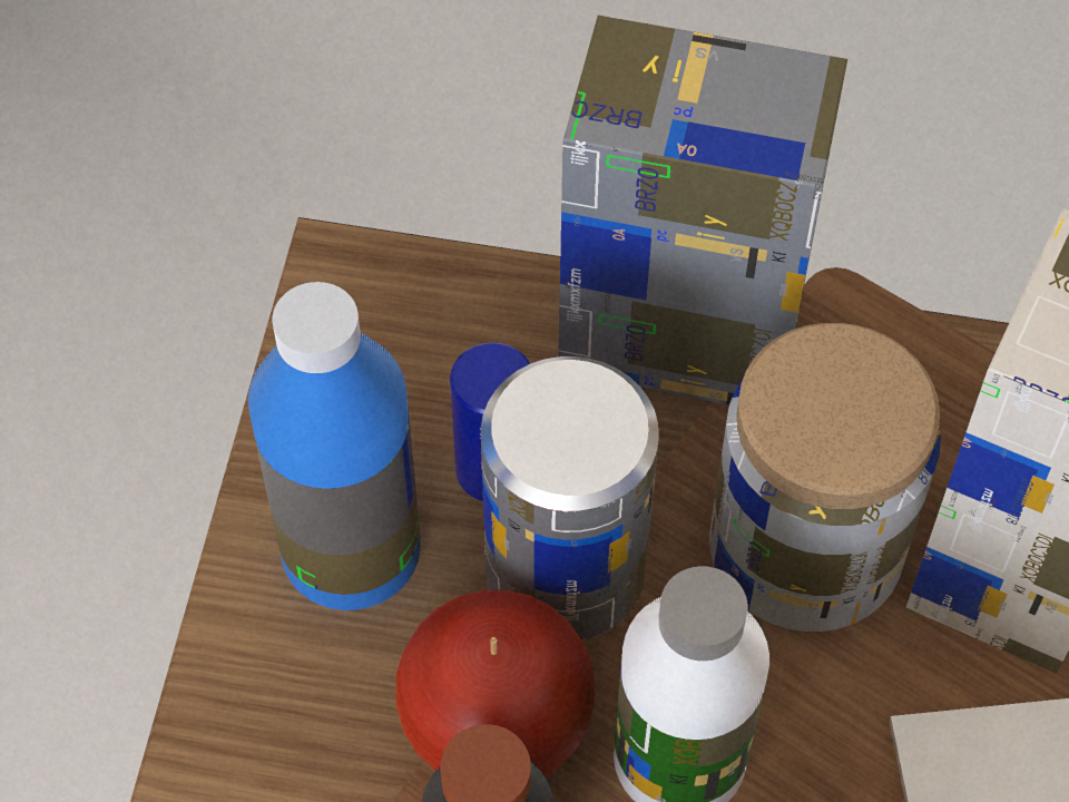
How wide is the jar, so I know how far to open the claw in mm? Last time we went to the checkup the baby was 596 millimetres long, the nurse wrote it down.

About 79 millimetres

